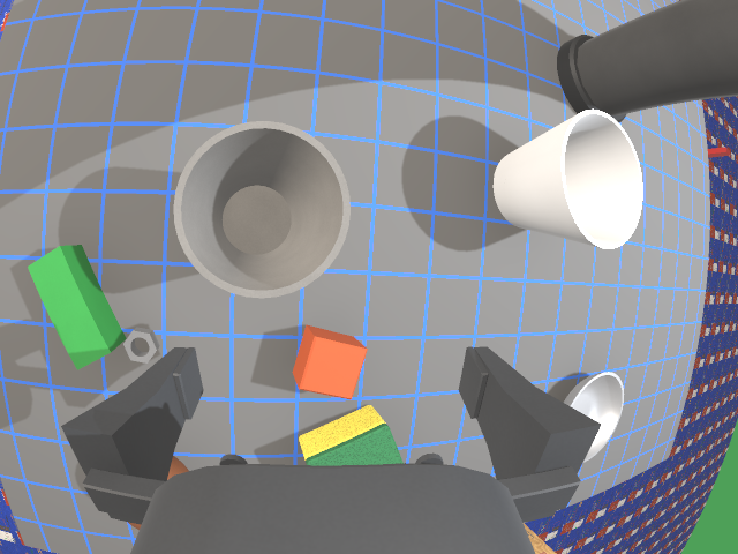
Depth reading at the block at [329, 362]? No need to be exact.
9 in
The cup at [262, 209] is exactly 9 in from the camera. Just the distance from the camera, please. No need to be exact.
9 in
